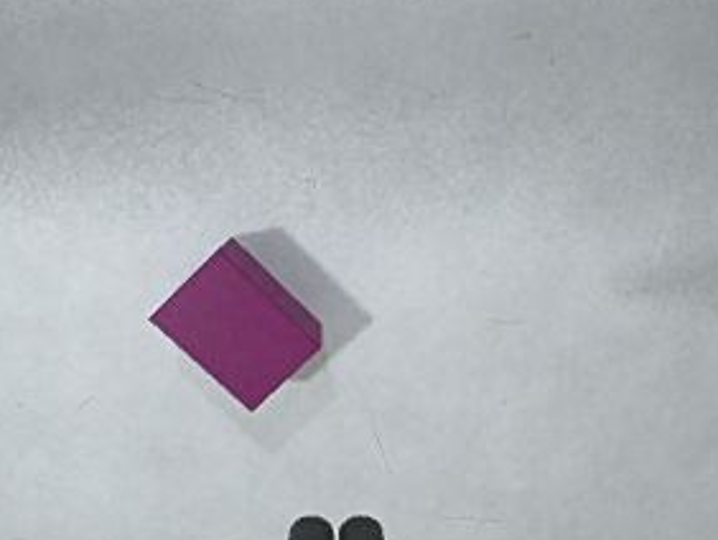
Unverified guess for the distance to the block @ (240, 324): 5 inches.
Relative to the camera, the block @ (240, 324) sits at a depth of 9.1 inches.
